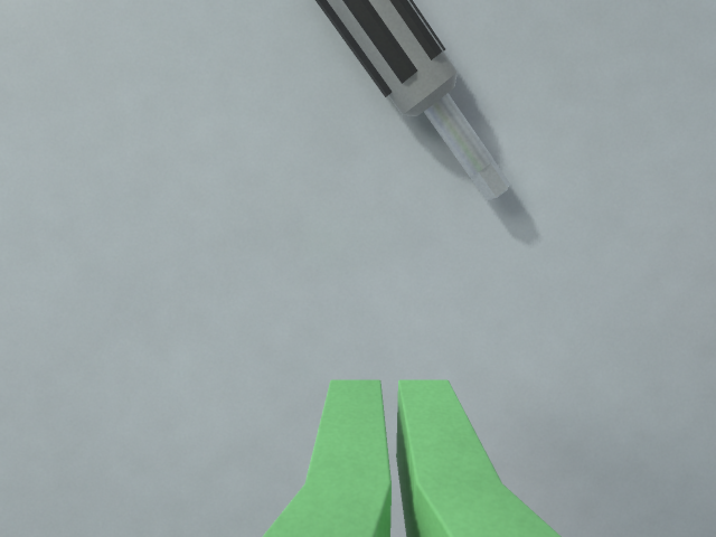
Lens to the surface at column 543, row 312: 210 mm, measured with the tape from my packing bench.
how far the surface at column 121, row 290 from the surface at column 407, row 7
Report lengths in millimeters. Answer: 142 mm.
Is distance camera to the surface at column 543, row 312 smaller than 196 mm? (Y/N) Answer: N.
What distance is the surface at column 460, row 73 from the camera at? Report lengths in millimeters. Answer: 189 mm.
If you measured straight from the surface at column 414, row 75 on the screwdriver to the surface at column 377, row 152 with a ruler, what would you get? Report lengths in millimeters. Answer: 34 mm.
